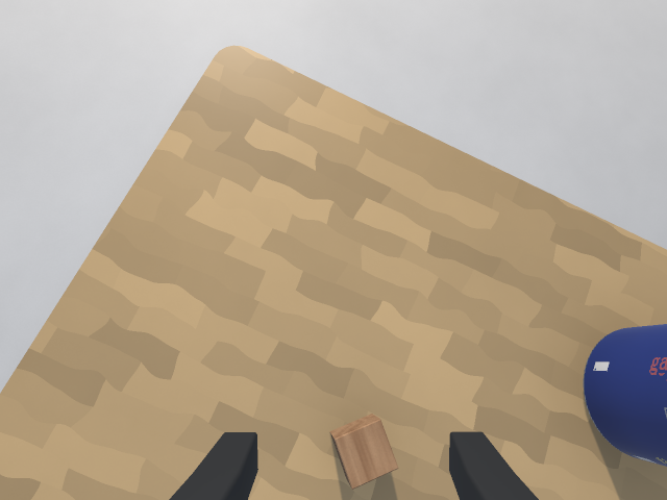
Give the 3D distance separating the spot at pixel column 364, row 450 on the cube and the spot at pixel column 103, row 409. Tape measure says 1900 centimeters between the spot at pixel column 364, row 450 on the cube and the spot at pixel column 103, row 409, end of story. That 1900 centimeters doesn't fit this picture. I'd estimate 13.2 centimeters.
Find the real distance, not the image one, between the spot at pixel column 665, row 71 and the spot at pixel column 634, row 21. about 4.4 centimeters
